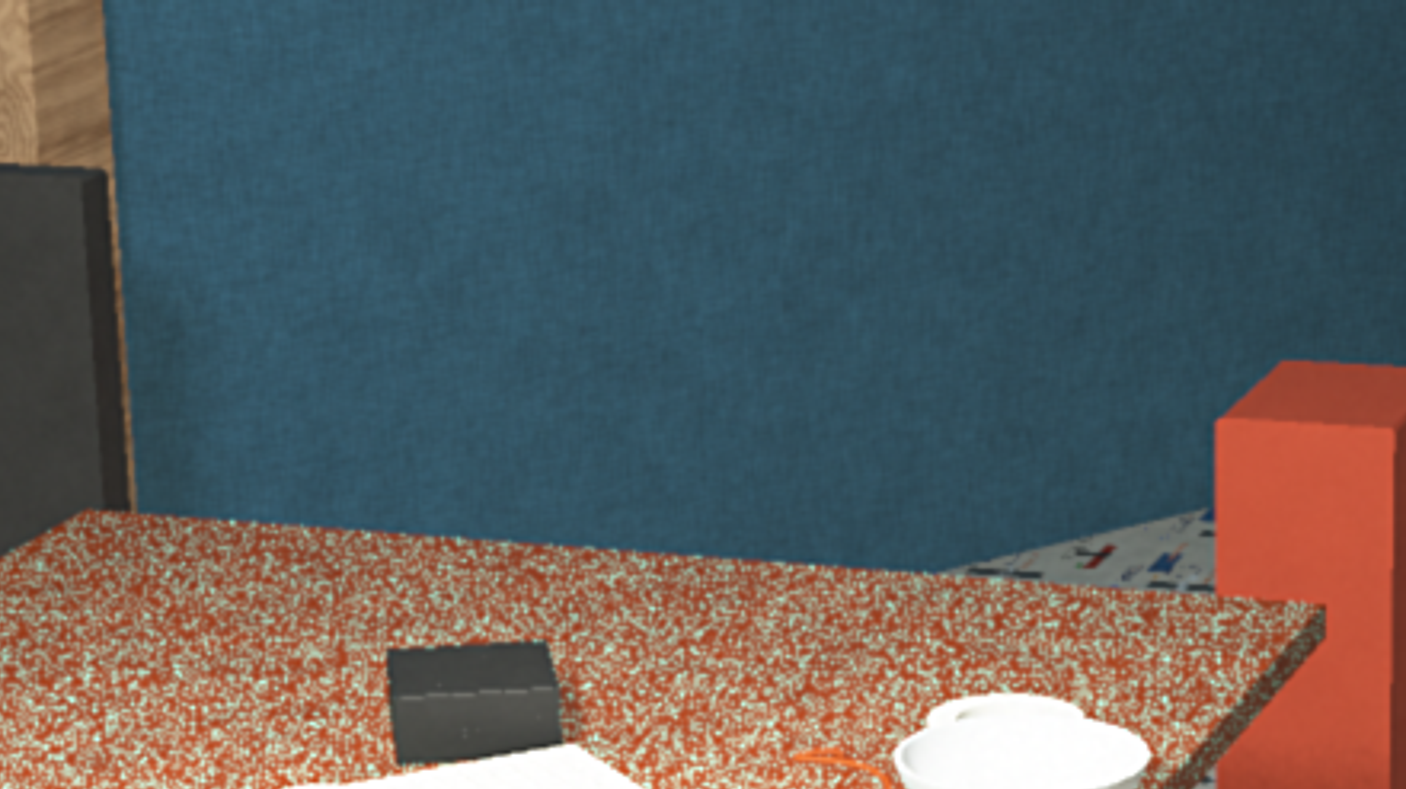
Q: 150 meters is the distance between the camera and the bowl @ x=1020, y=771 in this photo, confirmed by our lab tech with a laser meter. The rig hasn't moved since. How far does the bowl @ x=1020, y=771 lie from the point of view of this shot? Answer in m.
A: I think there's been a mix-up: it looks like 3.63 meters, not 150 meters.
